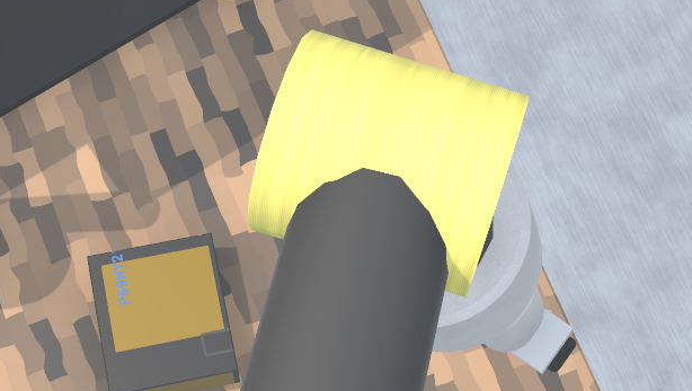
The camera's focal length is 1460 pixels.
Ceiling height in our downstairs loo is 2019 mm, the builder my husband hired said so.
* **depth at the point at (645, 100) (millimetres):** 1687
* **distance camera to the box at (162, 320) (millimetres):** 824
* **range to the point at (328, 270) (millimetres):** 397
